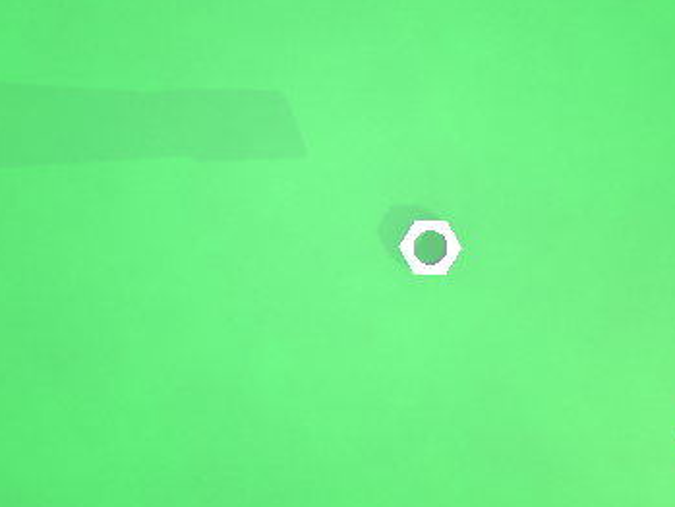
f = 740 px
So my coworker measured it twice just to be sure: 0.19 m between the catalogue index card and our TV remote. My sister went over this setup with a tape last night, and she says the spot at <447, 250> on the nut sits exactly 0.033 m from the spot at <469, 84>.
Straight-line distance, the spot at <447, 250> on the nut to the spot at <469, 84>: 0.033 m.
